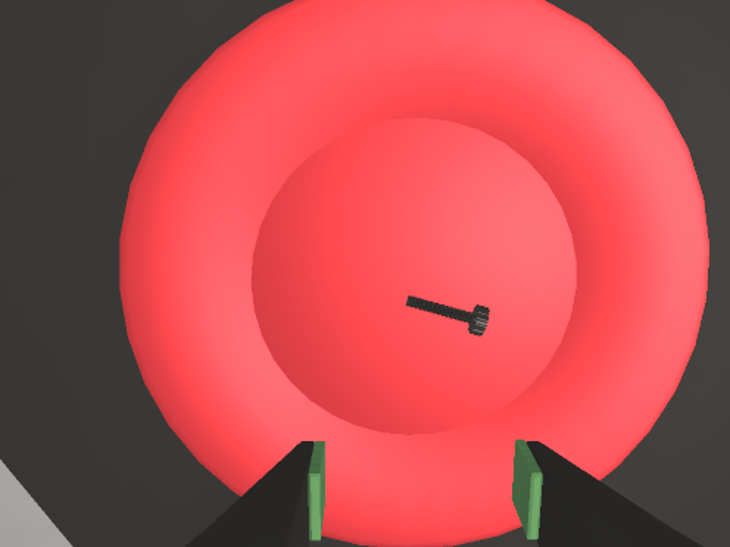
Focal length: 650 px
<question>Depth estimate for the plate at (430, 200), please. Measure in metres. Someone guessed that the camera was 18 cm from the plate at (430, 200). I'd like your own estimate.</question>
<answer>0.303 meters.</answer>
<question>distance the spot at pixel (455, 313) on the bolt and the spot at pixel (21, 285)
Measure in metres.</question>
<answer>0.207 meters.</answer>
